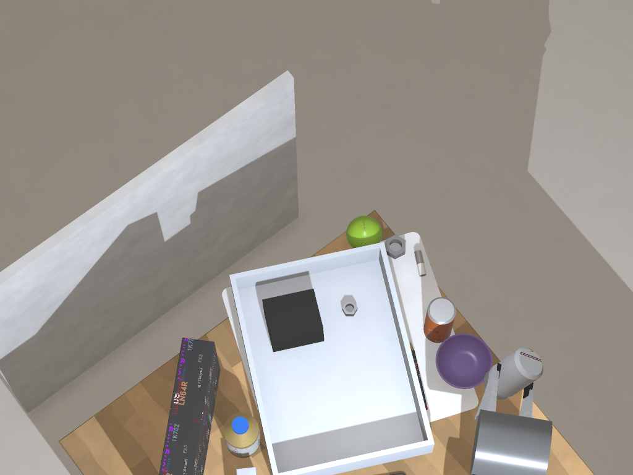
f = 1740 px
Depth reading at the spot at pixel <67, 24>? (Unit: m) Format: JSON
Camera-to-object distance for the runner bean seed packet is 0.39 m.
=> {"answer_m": 4.26}
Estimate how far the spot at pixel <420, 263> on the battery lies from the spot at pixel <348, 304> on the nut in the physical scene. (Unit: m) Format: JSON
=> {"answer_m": 0.16}
